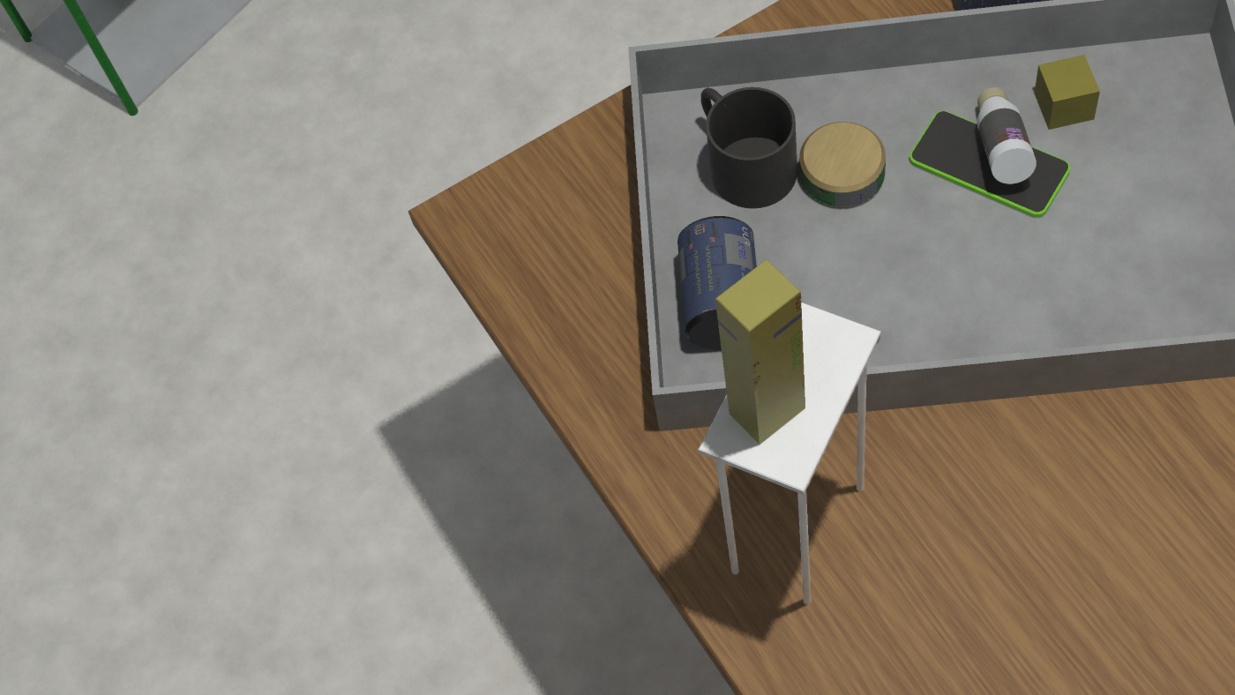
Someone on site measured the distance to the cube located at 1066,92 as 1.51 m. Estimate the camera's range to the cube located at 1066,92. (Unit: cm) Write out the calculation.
Distance from the camera = 151.0 cm, as given
No estimate is needed, so the answer is 151.0 cm.
